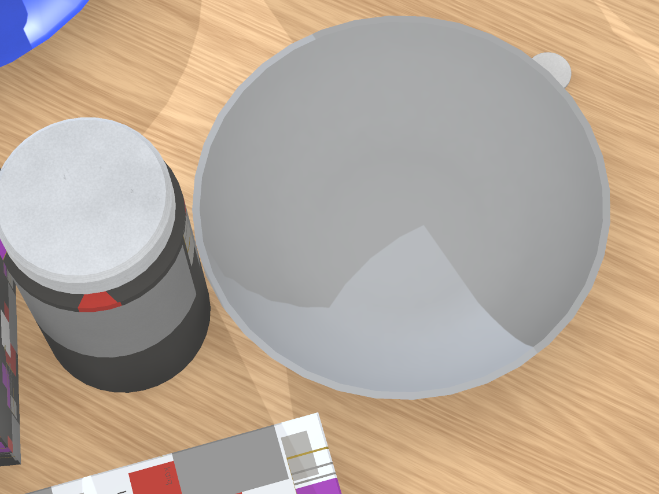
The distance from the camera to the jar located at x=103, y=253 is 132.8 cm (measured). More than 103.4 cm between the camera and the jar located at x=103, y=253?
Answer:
Yes
